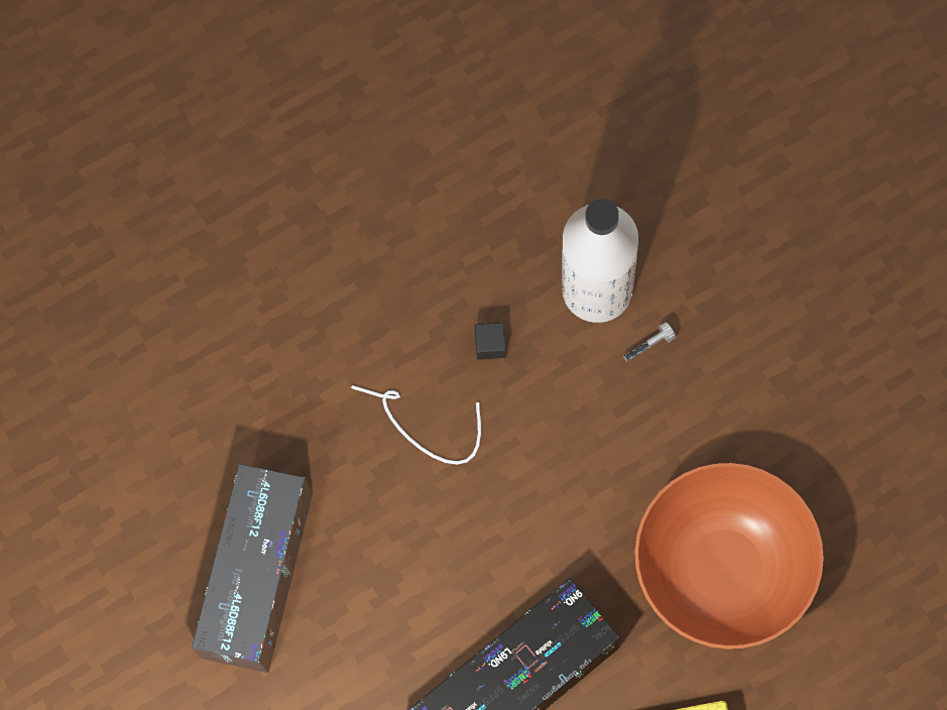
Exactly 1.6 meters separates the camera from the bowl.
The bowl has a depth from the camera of 1.6 meters.
